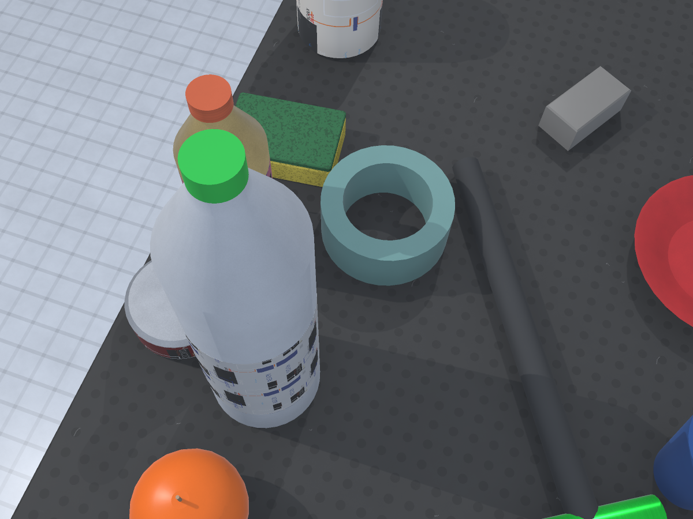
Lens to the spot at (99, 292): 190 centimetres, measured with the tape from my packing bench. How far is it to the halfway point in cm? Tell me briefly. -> That would be 95 centimetres.
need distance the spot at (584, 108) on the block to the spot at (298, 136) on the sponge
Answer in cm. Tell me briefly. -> I get 35.4 centimetres.
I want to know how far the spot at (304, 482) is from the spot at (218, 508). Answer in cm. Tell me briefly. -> 12.2 centimetres
